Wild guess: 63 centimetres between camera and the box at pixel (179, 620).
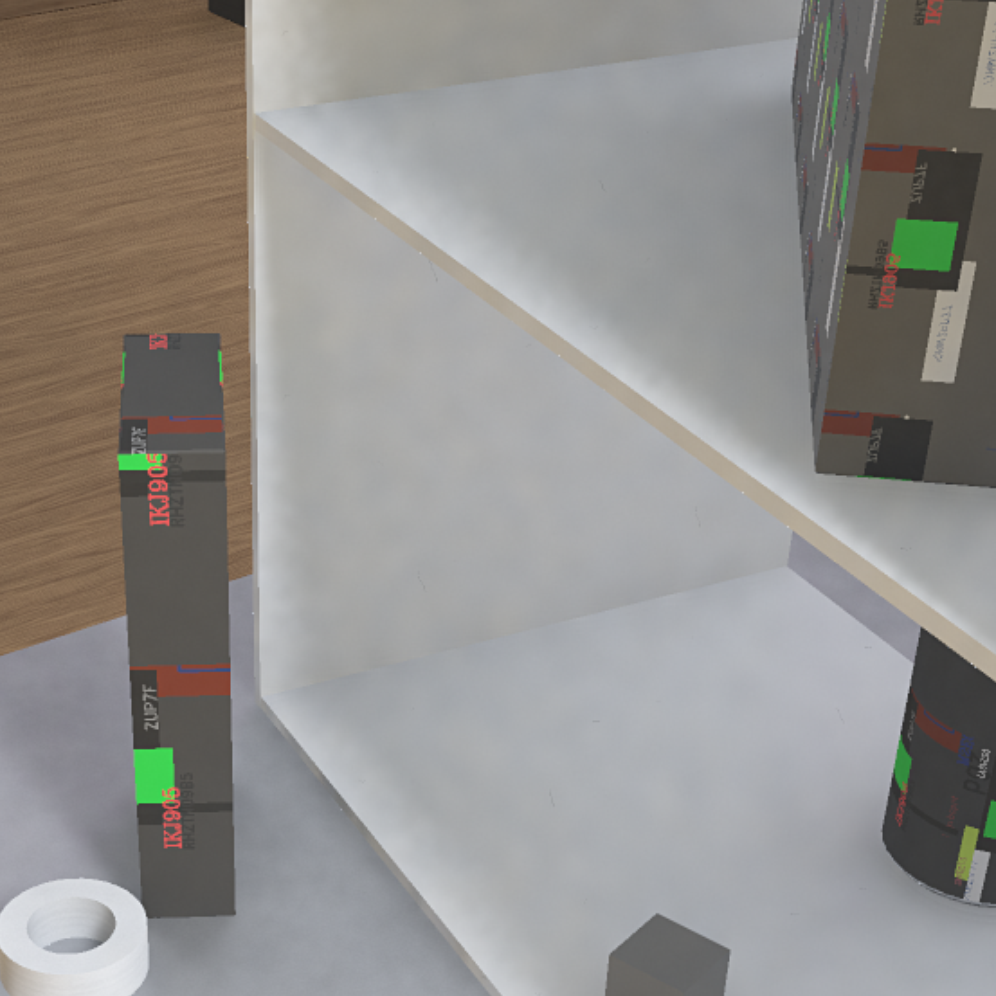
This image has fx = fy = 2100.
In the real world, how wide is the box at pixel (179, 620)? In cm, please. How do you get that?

Distance ≈ 71.8 cm
Endpoints: (128, 626), (227, 624)
Size in the image = √((227 - 128)² + (626 - 624)²) = 99 px
Physical size = distance · size in the image / focal length = 71.8 · 99 / 2100 = 3.4 cm
